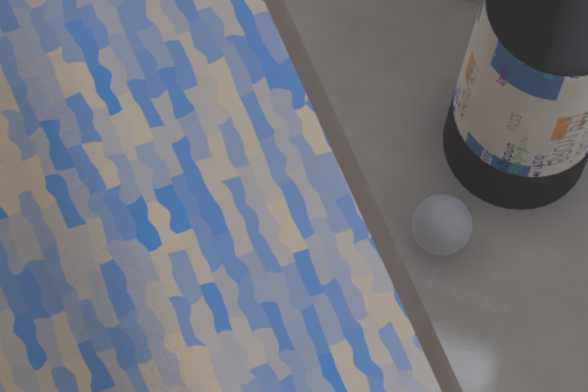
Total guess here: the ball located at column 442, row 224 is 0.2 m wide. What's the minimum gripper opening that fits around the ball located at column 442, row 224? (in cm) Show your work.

Depth ≈ 144.1 cm
Endpoints: (412, 224), (471, 224)
Span in pixels = 471 - 412 = 59 px
Focal length ≈ 2880 px
Real span = depth · span in pixels / focal length = 144.1 · 59 / 2880 = 3.0 cm
